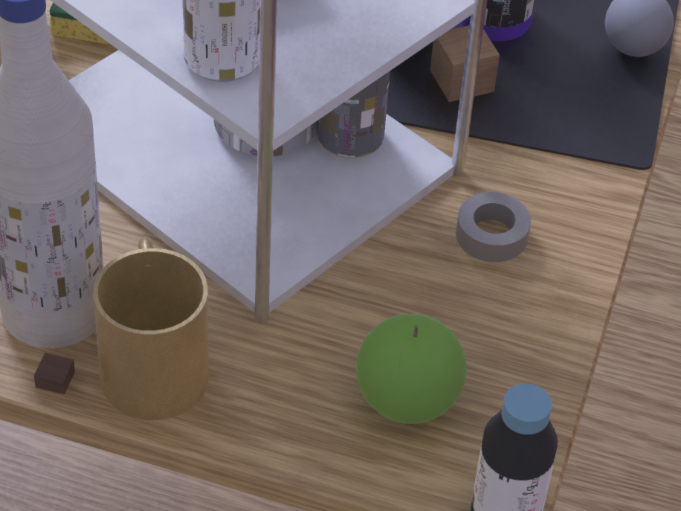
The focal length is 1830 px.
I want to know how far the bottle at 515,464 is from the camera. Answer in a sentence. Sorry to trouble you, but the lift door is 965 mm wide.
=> I'd say 1147 mm.
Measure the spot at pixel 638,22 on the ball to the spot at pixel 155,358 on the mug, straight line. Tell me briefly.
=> Somewhere around 532 mm.
